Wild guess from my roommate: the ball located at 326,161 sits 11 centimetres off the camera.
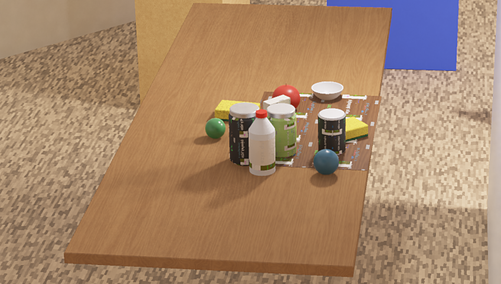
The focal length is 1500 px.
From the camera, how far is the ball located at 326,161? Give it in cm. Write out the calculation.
True size ~ 6.4 cm
Edges: (317, 153), (334, 170)
Apparent size = sqrt((334 - 317)**2 + (170 - 153)**2) = 24 px
Depth = focal length * true size / apparent size = 1500 * 6.4 / 24 = 400.0 cm
